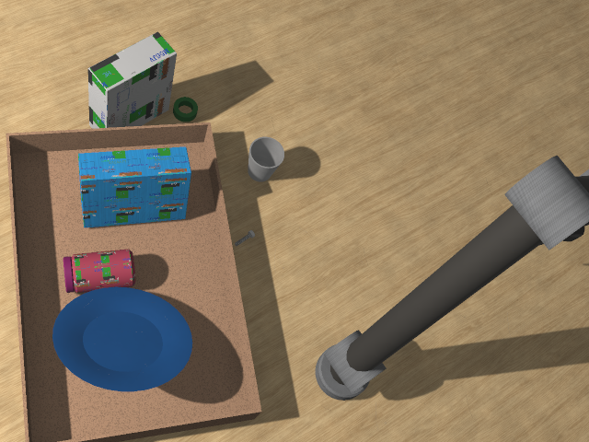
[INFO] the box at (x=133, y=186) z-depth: 1.43 m
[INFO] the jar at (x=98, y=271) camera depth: 1.42 m
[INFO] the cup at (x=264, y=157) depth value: 1.66 m
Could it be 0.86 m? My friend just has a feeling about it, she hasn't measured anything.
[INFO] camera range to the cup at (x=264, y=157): 1.66 m
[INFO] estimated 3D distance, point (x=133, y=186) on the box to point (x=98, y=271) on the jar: 0.17 m
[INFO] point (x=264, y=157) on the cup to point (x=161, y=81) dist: 0.27 m
